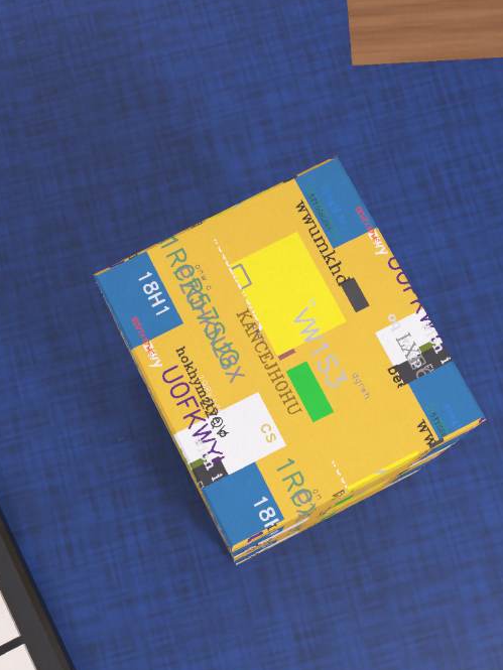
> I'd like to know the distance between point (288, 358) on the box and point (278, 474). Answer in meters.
roughly 0.029 m
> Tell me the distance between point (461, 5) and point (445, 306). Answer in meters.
roughly 0.117 m
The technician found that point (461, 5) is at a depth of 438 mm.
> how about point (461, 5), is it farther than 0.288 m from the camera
yes
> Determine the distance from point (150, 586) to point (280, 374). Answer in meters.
roughly 0.138 m
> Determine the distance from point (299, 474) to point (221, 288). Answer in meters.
roughly 0.05 m
